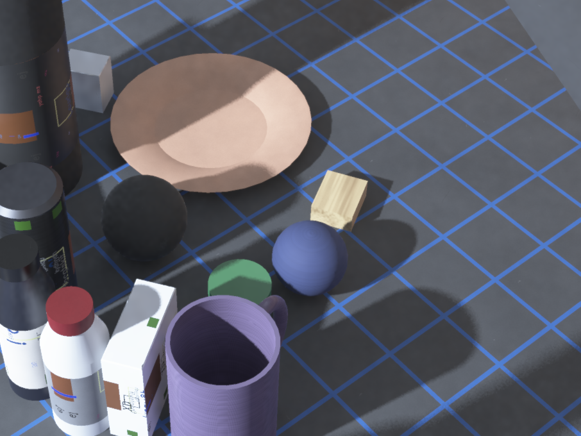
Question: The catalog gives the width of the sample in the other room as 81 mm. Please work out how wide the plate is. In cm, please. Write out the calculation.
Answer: Depth ≈ 103.3 cm
Edge pixels: (110, 122), (310, 122)
Apparent size = 310 − 110 = 200 px
Focal length ≈ 1210 px
Actual size = depth × apparent size ÷ focal length = 103.3 × 200 ÷ 1210 = 17.1 cm
